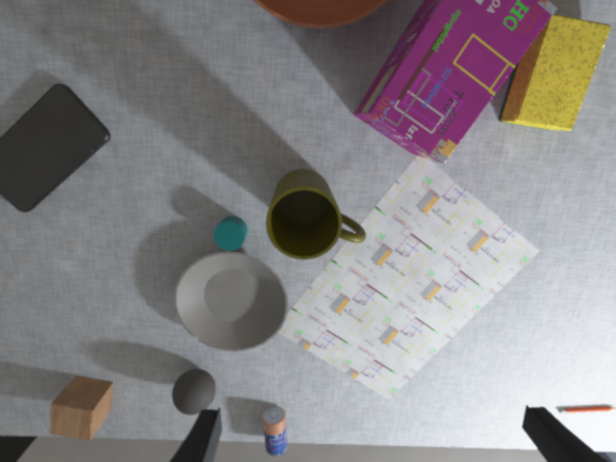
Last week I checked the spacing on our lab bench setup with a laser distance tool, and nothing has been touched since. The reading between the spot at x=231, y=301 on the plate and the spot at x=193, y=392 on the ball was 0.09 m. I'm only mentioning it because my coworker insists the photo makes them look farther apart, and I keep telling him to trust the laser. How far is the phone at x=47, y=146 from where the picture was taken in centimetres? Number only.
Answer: 27.1
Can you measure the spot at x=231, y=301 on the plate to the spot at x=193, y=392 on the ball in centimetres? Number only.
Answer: 9
